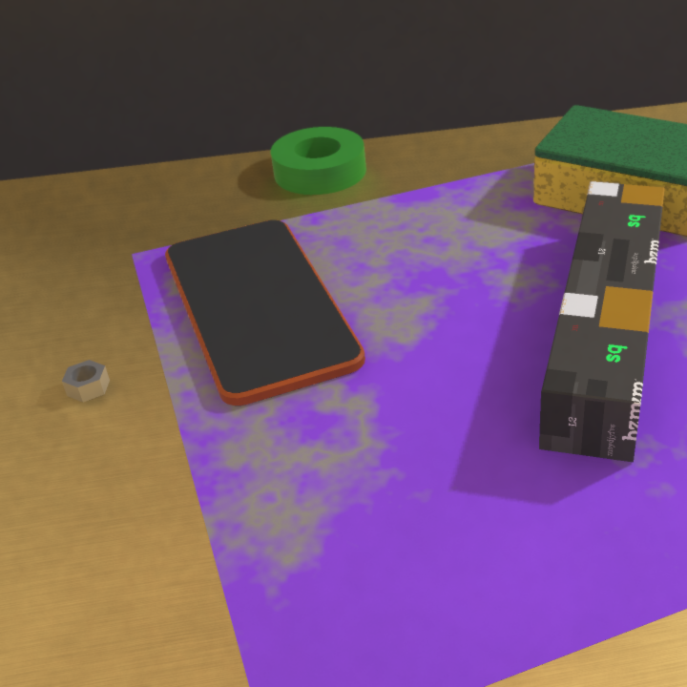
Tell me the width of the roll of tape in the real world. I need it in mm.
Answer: around 62 mm
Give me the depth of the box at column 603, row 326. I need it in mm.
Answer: around 465 mm
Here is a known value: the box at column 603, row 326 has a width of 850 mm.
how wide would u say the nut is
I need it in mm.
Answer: around 21 mm
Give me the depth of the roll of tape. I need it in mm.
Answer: around 642 mm
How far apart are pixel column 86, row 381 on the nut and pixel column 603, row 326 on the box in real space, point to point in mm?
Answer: around 260 mm
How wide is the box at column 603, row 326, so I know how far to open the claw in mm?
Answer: I think there's been a mix-up: it looks like 43 mm, not 850 mm.
